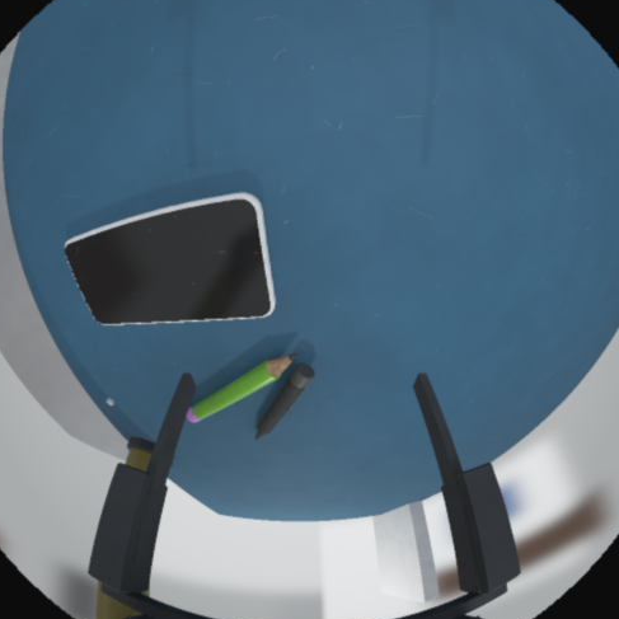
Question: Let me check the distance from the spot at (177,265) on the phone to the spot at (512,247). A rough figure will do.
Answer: 9 inches

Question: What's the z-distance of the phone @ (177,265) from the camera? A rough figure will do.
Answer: 5 inches

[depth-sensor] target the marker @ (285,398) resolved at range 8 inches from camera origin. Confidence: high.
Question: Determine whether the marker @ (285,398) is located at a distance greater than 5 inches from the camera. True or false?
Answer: true

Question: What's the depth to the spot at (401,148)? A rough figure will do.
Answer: 4 inches

